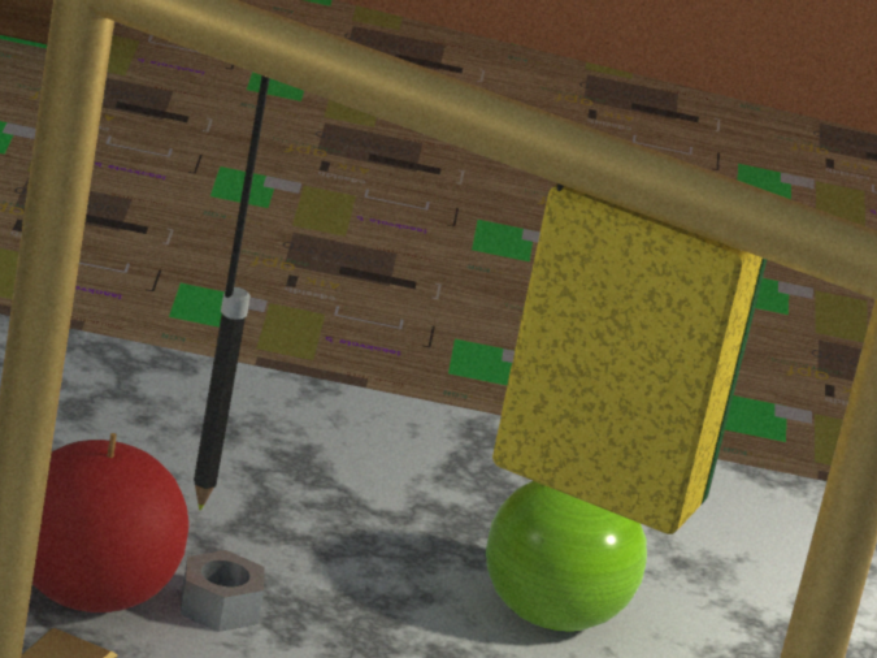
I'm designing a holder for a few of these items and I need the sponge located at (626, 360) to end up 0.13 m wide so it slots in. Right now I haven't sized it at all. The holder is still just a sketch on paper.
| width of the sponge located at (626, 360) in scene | 0.07 m. |
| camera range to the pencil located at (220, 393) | 1.31 m. |
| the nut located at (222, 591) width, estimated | 0.03 m. |
